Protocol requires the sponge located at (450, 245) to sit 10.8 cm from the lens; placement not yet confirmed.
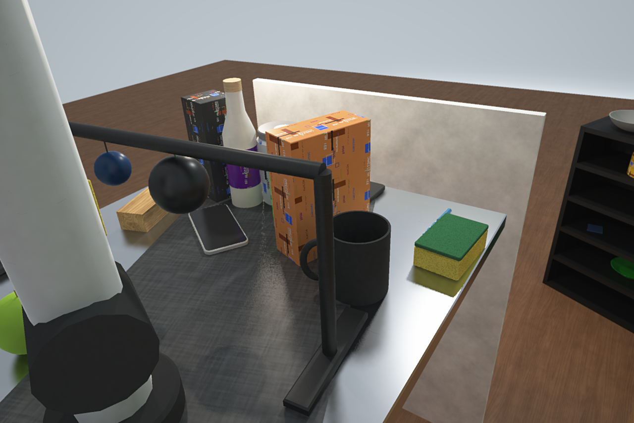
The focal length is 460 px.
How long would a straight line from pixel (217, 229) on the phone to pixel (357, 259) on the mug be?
30.6 cm

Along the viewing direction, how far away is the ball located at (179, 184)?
48.4 cm

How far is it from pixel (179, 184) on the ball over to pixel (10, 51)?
21.9 cm

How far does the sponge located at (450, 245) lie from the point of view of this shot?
65.5 cm

